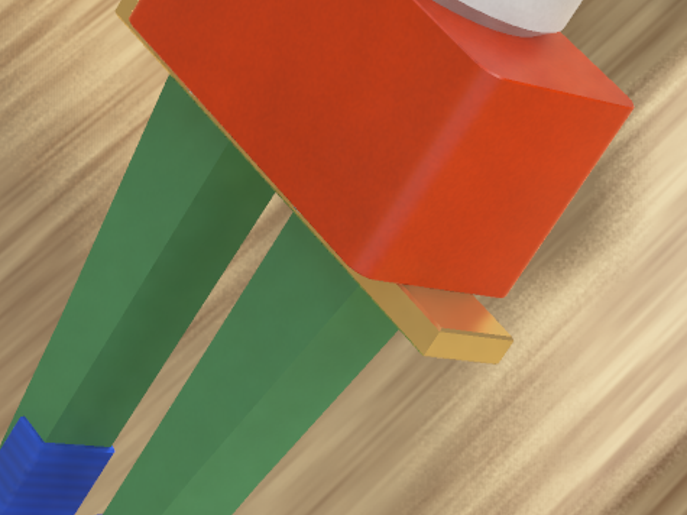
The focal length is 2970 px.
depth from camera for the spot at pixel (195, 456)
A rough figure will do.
The depth is 52 centimetres.
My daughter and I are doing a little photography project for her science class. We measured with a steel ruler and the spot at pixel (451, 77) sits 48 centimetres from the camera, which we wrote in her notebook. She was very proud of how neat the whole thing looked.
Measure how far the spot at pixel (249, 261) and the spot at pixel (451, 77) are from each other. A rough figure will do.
Straight line: 48 centimetres.
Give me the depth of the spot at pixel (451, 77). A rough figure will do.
It's 48 centimetres.
